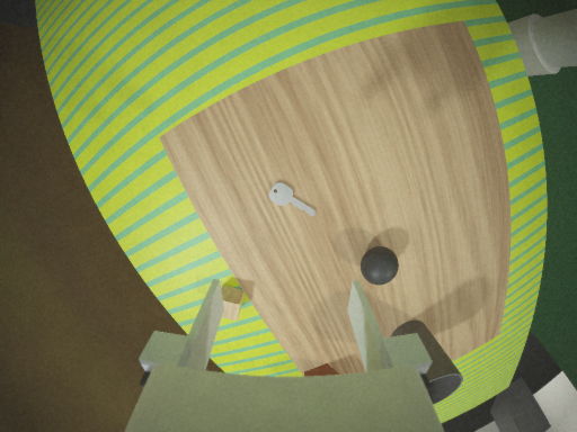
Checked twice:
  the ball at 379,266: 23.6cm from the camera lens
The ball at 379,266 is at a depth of 23.6cm.
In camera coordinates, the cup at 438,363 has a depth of 21.9cm.
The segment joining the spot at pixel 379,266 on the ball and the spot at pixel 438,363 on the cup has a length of 15.2cm.
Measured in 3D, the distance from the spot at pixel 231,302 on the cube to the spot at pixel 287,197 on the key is 13.8cm.
